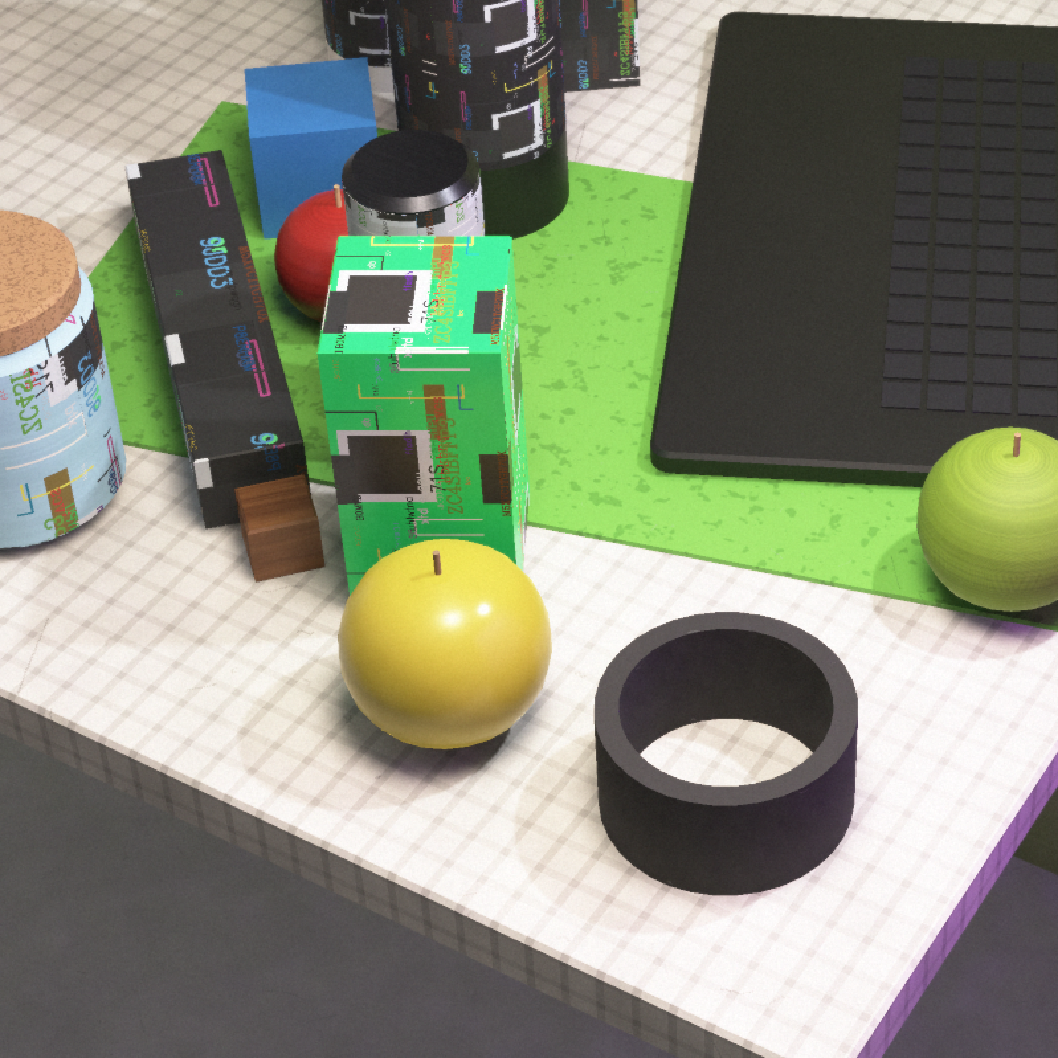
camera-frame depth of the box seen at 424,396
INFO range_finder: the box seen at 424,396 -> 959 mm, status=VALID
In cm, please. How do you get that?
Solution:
Distance = 95.9 cm (as stated)
Answer: 95.9 cm
